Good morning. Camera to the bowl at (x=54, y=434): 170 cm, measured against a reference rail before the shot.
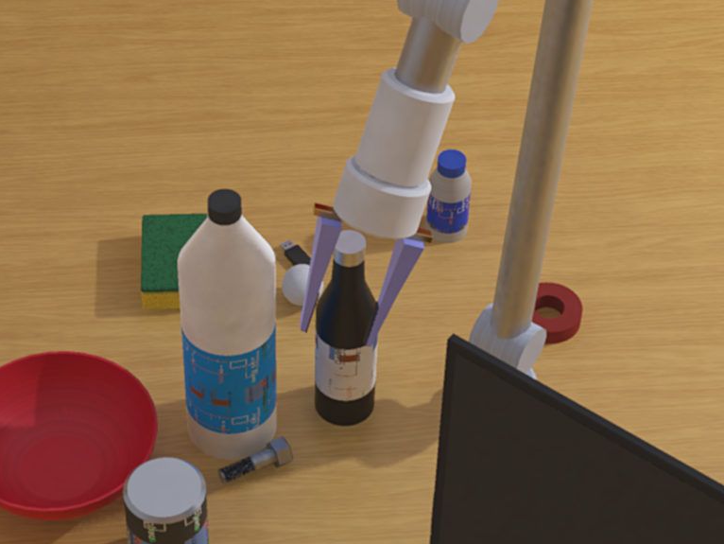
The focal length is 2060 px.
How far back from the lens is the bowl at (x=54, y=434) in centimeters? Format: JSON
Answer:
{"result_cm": 170}
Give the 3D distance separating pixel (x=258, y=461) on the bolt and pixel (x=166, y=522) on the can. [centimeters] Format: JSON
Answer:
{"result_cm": 15}
